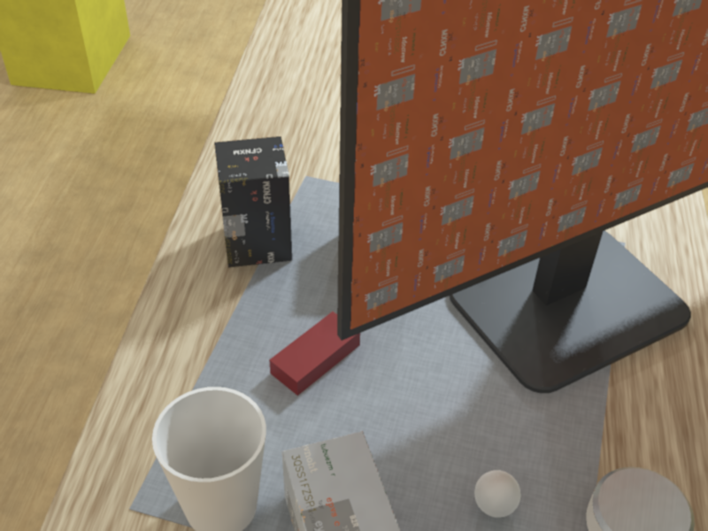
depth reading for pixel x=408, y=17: 58.5cm.
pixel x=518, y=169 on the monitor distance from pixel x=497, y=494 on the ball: 27.6cm.
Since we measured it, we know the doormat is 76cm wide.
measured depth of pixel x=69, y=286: 181.2cm.
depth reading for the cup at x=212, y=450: 78.2cm.
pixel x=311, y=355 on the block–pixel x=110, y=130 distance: 147.3cm.
